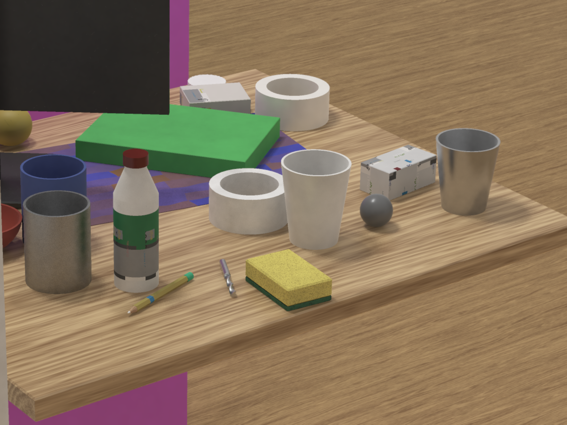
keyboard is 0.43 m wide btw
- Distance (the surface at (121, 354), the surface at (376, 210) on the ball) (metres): 0.46
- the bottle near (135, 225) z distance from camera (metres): 2.35
